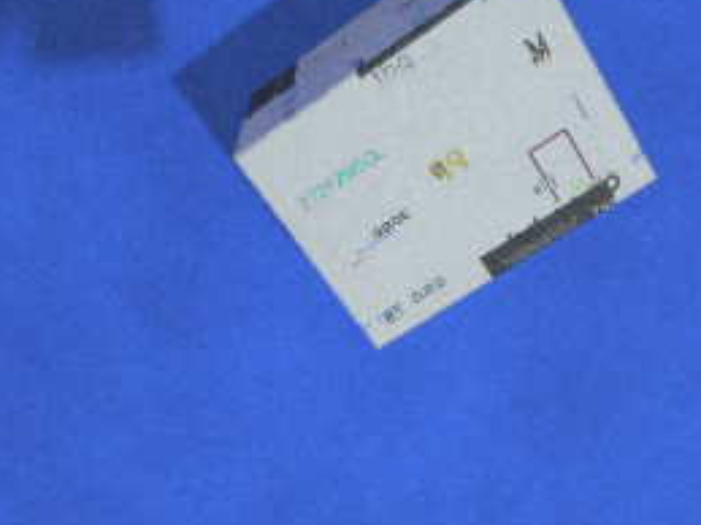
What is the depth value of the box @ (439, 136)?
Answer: roughly 278 mm
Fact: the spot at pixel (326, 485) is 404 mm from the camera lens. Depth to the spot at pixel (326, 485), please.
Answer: 404 mm
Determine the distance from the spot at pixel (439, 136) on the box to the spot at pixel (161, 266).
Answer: roughly 132 mm
